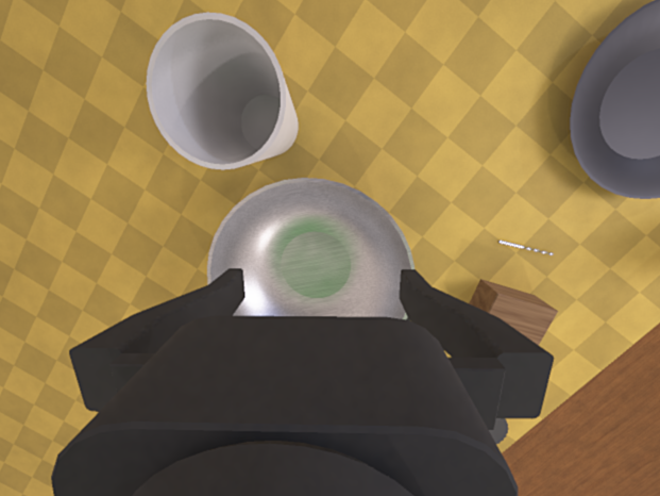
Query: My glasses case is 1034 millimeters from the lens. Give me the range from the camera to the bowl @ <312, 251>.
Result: 294 millimeters
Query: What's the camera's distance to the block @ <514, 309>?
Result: 263 millimeters
